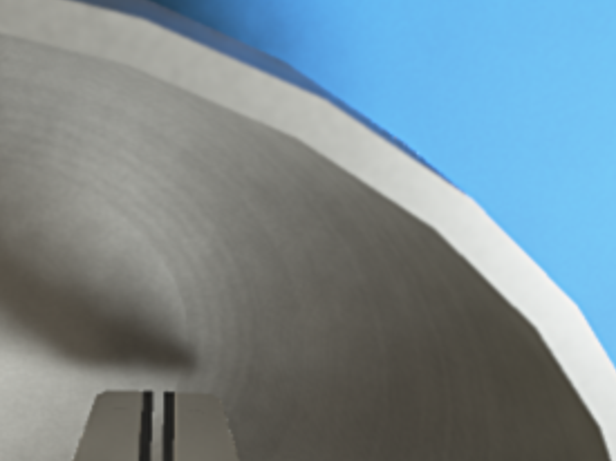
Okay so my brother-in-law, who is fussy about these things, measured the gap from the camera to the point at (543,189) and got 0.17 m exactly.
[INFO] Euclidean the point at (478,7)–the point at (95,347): 0.091 m
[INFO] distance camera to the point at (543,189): 0.17 m
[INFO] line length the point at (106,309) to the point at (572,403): 0.089 m
